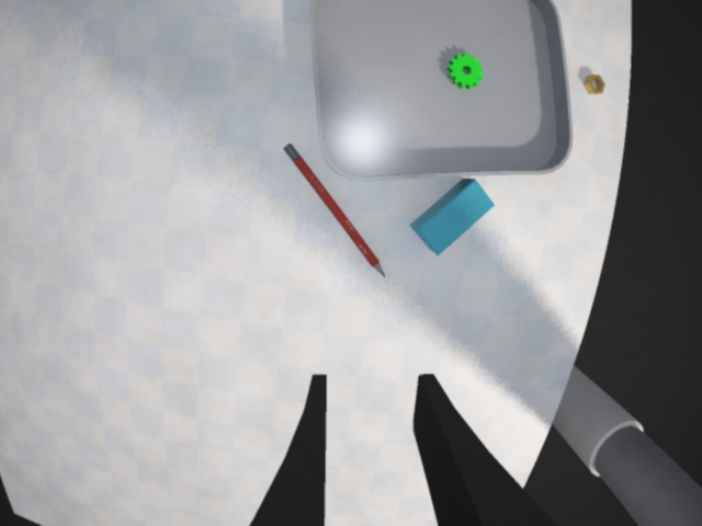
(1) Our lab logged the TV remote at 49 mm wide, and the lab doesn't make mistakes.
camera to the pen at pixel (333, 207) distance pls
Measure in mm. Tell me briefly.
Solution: Roughly 361 mm.
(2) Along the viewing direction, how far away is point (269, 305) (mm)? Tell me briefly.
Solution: 385 mm from the camera.
